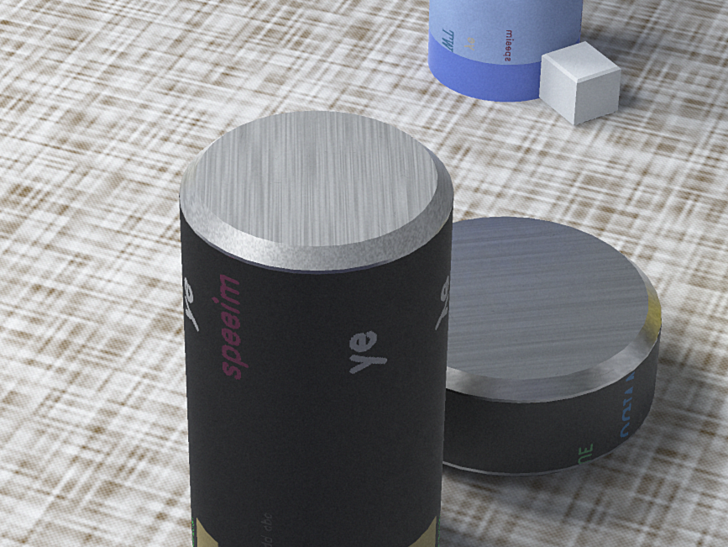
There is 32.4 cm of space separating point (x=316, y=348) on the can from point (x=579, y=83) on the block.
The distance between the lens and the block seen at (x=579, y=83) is 98.9 cm.
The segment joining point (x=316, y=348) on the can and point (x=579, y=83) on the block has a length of 32.4 cm.
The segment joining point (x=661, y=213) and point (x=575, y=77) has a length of 7.3 cm.
